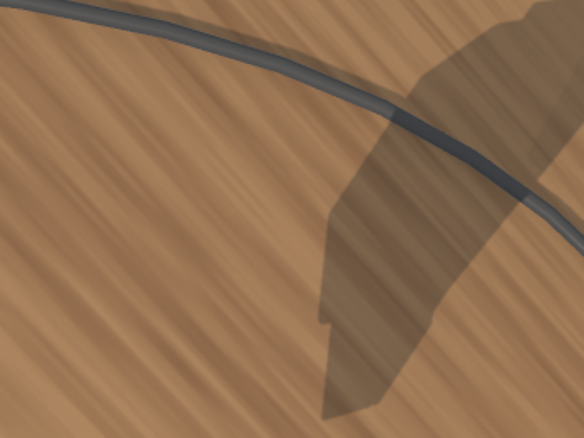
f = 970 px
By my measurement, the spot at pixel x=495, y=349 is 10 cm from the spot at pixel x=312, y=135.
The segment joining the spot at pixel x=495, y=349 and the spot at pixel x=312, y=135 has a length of 10 cm.
